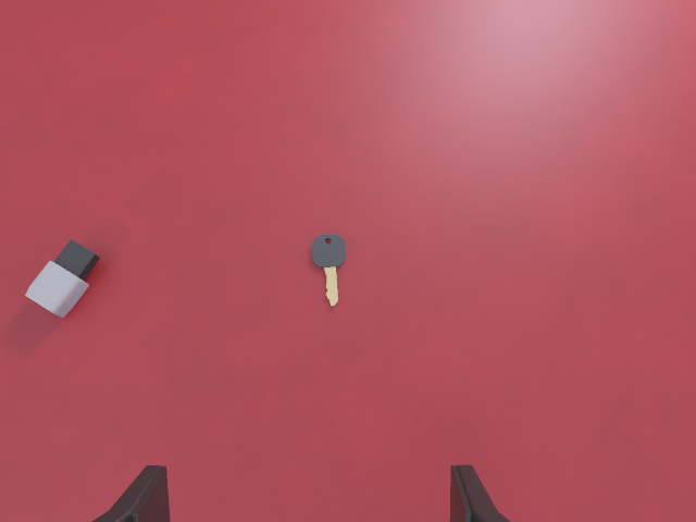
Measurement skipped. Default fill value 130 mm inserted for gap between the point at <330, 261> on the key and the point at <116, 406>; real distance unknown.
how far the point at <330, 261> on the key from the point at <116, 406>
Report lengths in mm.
Roughly 150 mm
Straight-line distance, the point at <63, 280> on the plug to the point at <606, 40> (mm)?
Roughly 395 mm
